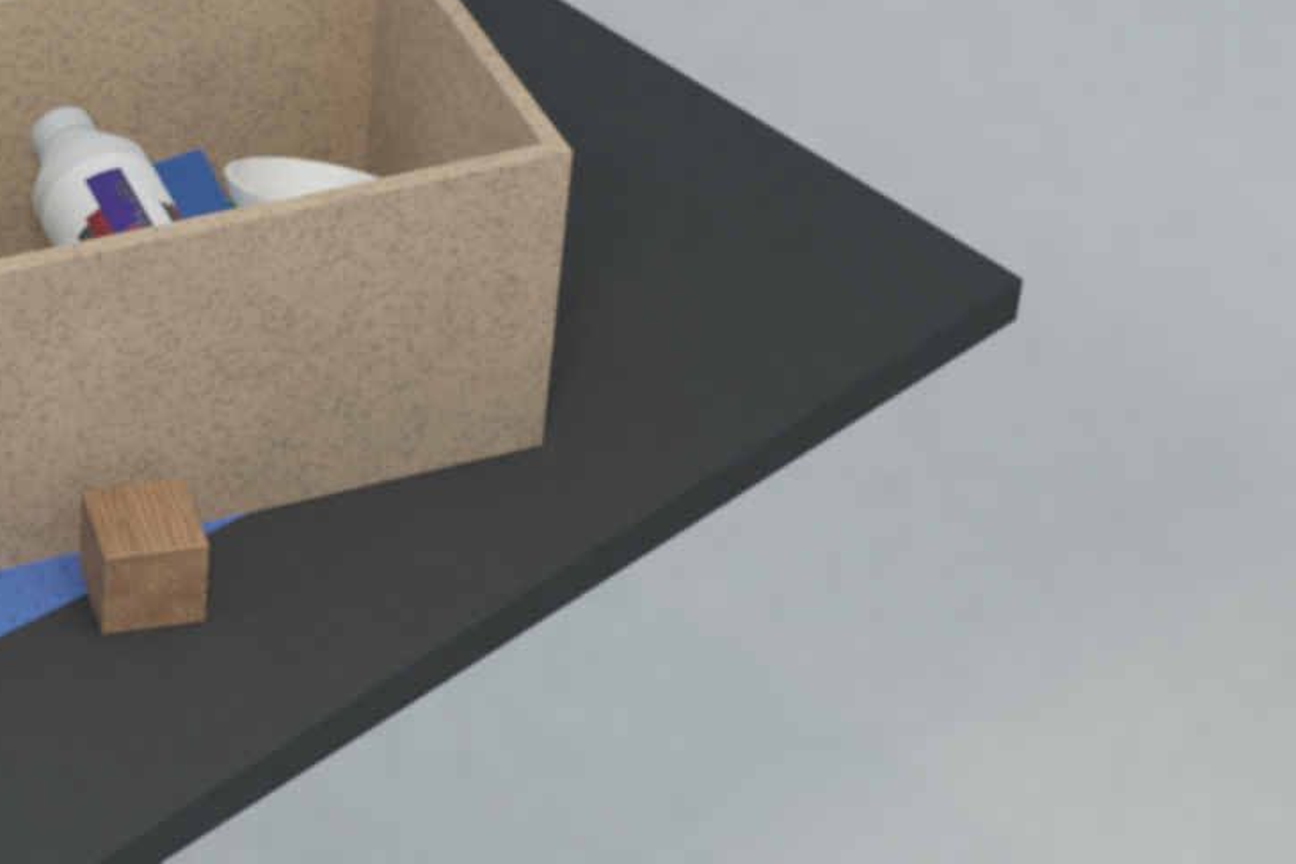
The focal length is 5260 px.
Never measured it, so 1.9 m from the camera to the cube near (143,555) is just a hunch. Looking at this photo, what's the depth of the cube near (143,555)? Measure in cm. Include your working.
Physical size: about 5.9 cm
Edges: (80, 564), (207, 548)
Apparent size = sqrt((207 - 80)^2 + (564 - 548)^2) = 128 px
Depth = focal length * physical size / apparent size = 5260 * 5.9 / 128 = 242.5 cm
